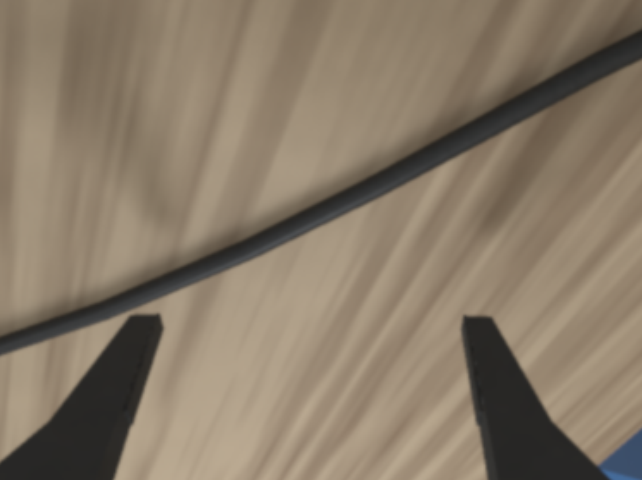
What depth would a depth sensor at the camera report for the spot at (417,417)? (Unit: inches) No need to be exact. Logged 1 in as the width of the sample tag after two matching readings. 8 in
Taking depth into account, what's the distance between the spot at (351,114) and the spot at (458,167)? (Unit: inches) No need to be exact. 1 in
